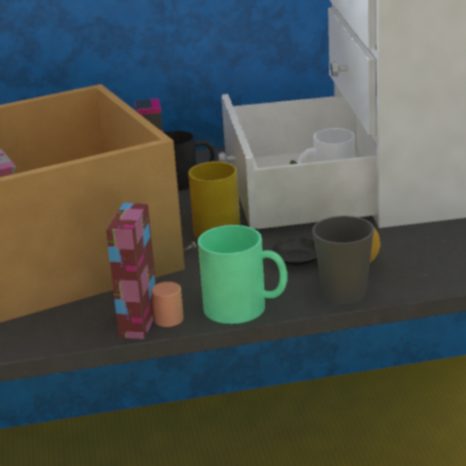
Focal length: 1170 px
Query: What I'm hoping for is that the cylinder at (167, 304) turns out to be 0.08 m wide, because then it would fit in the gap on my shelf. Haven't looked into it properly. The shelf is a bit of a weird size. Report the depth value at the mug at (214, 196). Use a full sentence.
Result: The mug at (214, 196) is at a depth of 1.9 m.
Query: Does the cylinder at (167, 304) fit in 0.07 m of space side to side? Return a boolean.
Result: True
